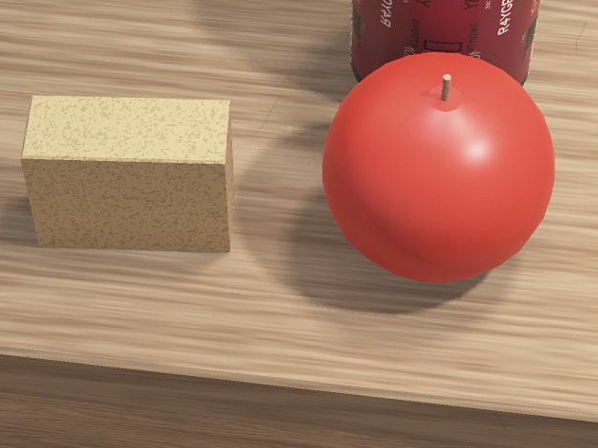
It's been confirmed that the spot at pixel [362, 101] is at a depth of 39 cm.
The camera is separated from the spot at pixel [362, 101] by 39 cm.
